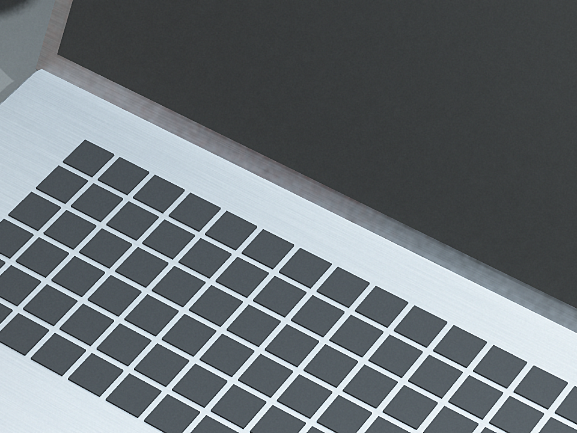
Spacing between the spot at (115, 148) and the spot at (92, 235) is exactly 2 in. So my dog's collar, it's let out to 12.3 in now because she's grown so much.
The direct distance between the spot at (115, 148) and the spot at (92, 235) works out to 2 in.
